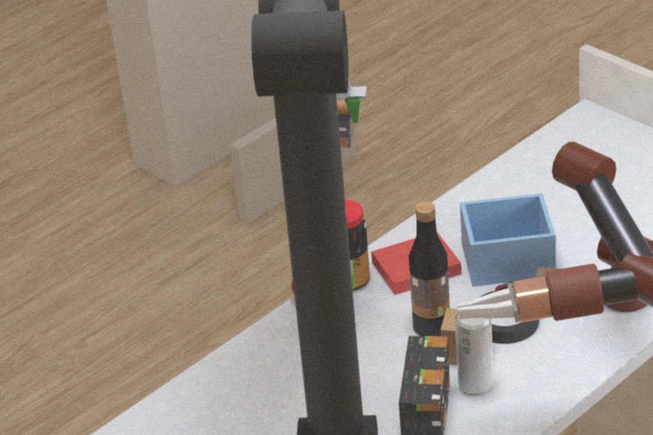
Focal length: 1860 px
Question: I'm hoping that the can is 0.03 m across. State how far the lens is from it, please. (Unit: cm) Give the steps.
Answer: True size ~ 5.2 cm
Edges: (457, 353), (492, 352)
Size in the image = sqrt((492 - 457)**2 + (353 - 352)**2) = 35 px
Distance from the camera = focal length * true size / size in the image = 1860 * 5.2 / 35 = 276.3 cm
